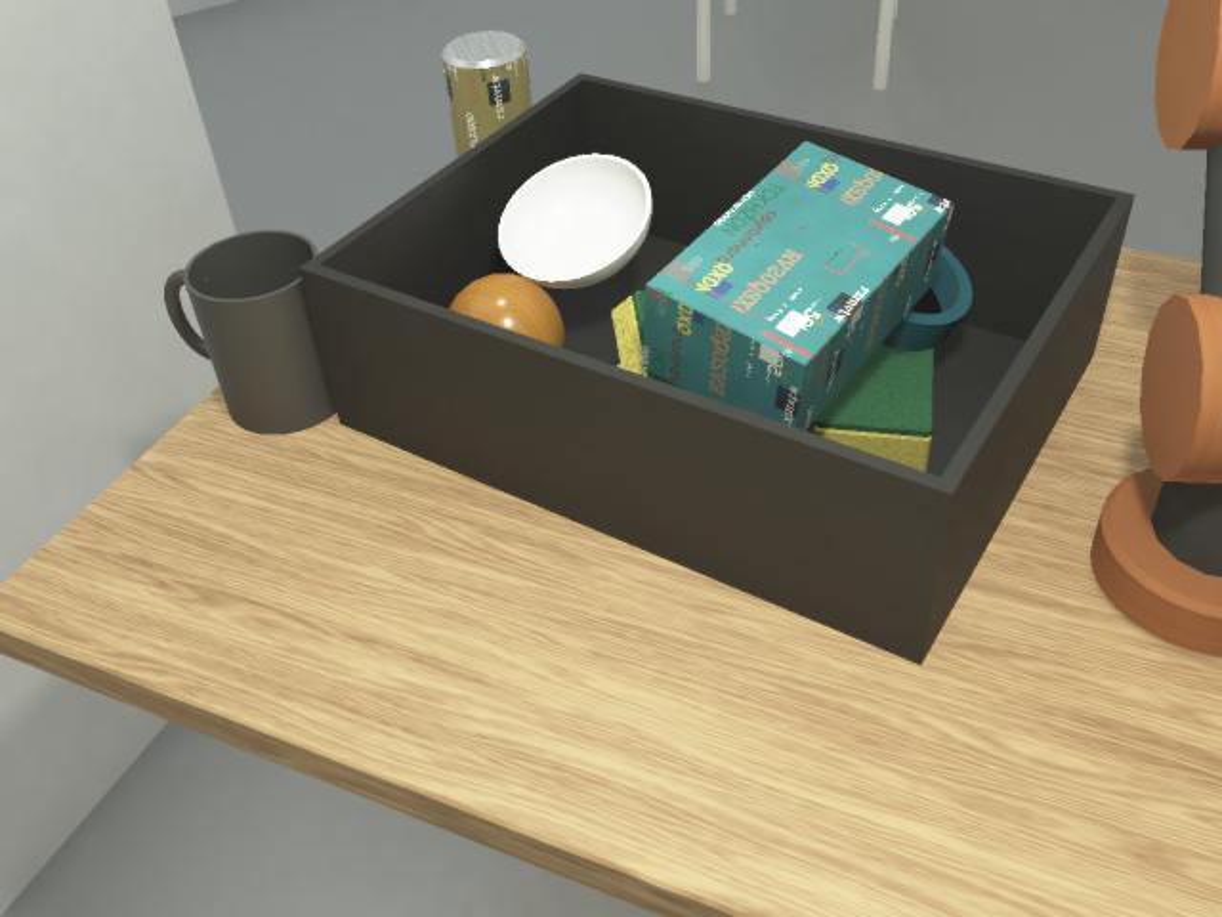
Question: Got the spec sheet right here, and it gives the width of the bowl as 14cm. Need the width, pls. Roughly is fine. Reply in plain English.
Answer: 14cm wide.

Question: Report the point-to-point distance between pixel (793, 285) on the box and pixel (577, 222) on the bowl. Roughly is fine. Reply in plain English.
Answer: It comes to 31cm.

